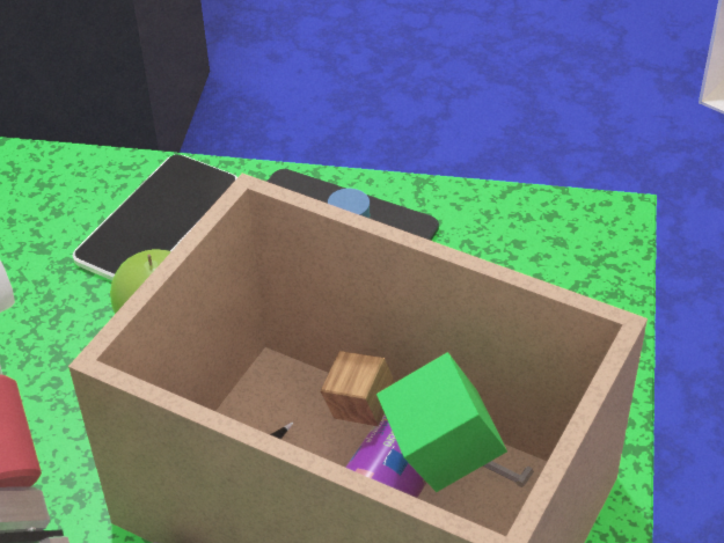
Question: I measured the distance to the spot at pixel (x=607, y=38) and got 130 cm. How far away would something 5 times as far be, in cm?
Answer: 650 cm.

